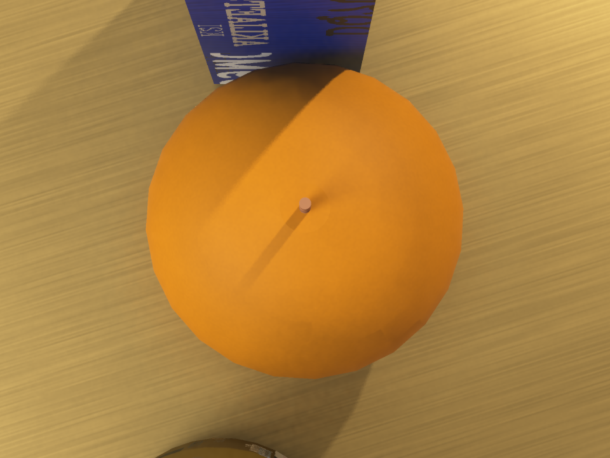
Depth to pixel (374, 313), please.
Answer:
Roughly 31.2 cm
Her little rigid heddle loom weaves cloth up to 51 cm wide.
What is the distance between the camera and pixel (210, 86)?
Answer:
Roughly 37.7 cm
